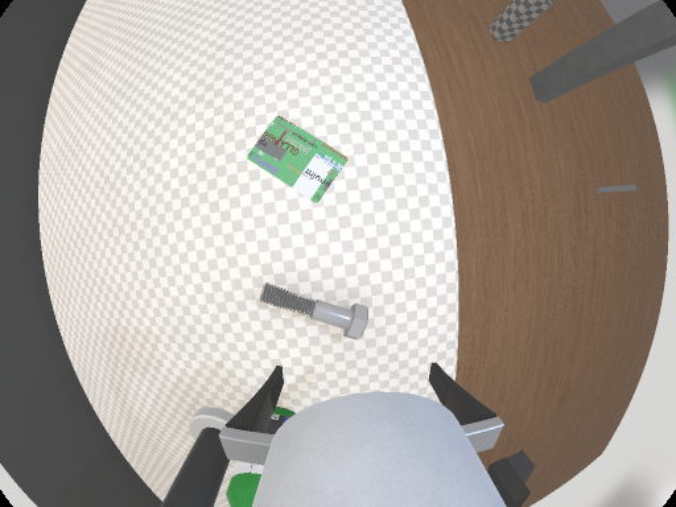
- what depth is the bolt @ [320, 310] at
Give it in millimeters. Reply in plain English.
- The bolt @ [320, 310] sits about 226 millimeters away.
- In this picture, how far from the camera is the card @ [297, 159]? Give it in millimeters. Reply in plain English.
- 233 millimeters from the camera.
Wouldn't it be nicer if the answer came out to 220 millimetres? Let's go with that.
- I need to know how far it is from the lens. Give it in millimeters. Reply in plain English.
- Approximately 233 millimeters.
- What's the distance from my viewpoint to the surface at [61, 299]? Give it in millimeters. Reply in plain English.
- 239 millimeters from the camera.
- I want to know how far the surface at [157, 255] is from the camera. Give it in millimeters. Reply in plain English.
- It's roughly 239 millimeters from the lens.
